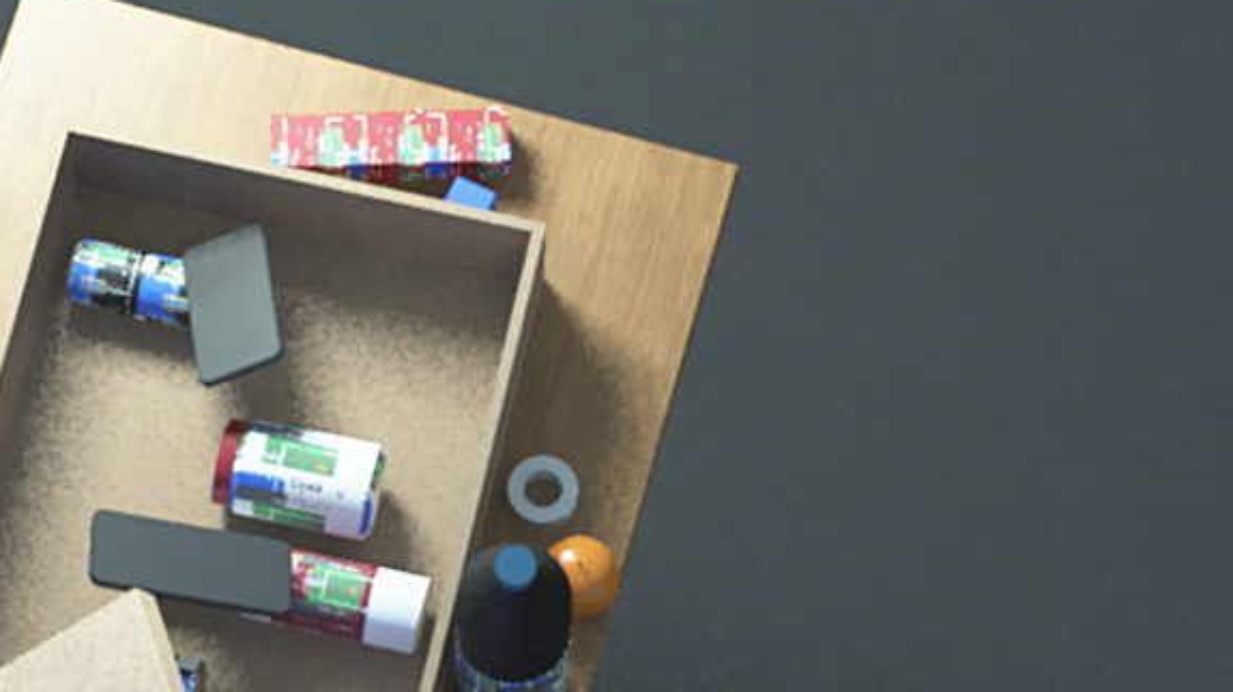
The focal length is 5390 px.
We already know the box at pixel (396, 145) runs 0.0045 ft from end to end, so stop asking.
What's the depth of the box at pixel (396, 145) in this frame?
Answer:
14.4 ft
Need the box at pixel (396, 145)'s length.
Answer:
Roughly 0.6 ft. The 0.0045 ft figure must have the wrong number or unit.
